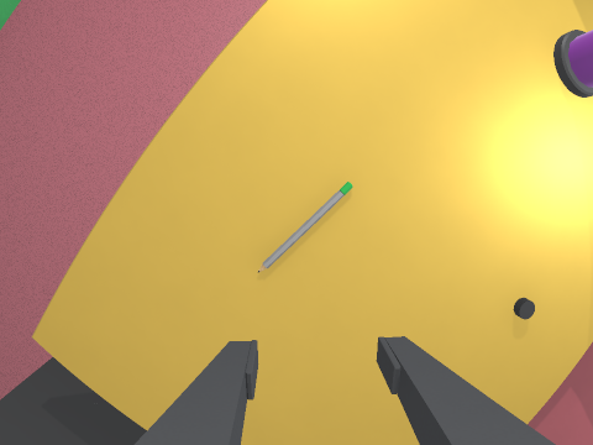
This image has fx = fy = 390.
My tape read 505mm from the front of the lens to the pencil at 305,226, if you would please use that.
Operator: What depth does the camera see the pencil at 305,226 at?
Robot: 505mm
